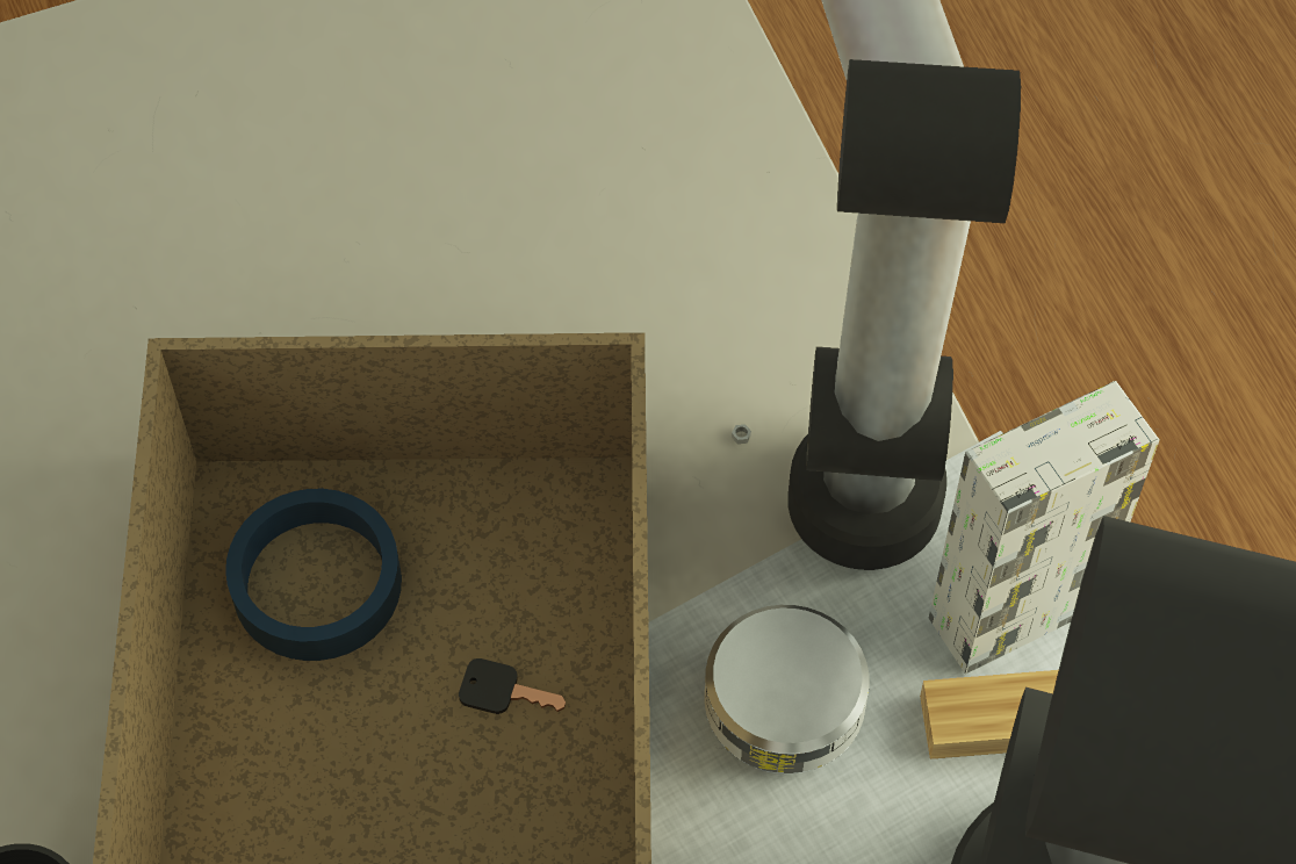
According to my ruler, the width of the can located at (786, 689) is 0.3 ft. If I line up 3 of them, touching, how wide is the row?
0.9 ft
